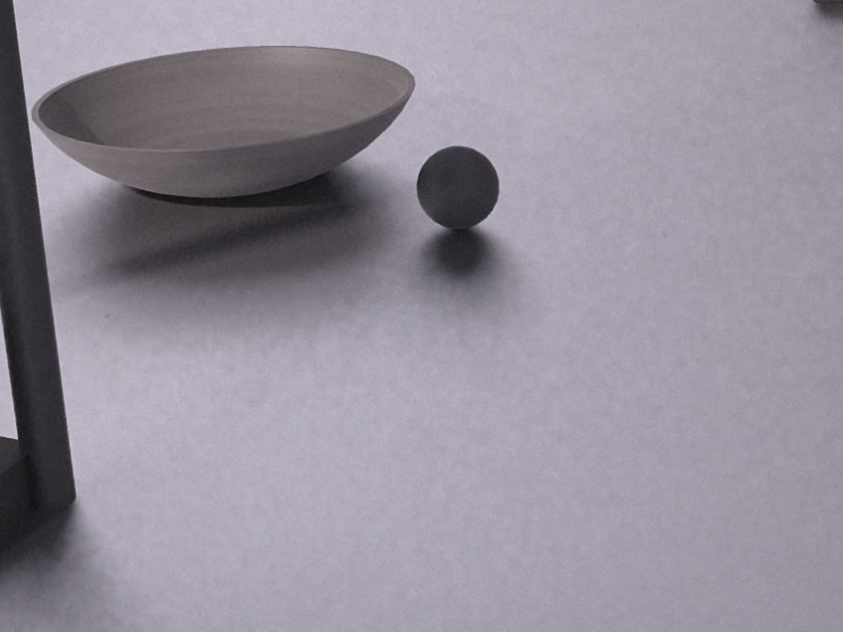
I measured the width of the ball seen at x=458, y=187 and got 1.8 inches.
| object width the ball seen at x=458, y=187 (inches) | 1.8 |
